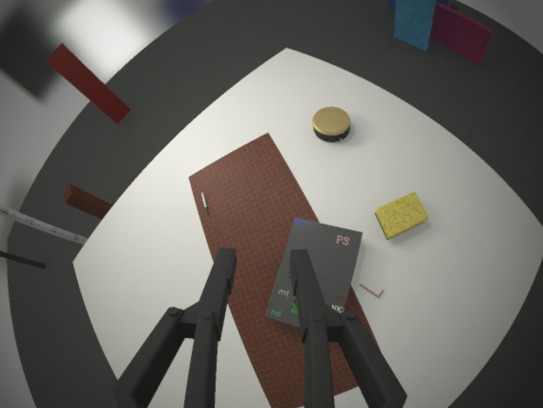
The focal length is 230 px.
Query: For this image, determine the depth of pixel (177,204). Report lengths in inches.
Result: ~21.4 inches
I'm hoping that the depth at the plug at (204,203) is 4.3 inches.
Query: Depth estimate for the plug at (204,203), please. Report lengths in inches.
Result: ~20.1 inches
